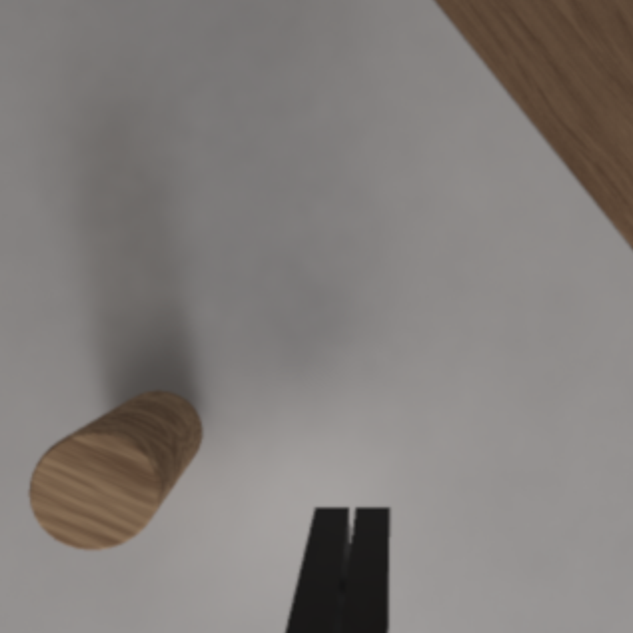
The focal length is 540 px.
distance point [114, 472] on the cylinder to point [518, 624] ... 195 millimeters.
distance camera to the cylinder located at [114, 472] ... 168 millimeters.
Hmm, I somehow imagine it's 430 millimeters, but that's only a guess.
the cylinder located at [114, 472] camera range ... 168 millimeters.
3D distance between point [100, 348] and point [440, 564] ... 173 millimeters.
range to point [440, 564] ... 239 millimeters.
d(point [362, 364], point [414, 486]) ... 60 millimeters.
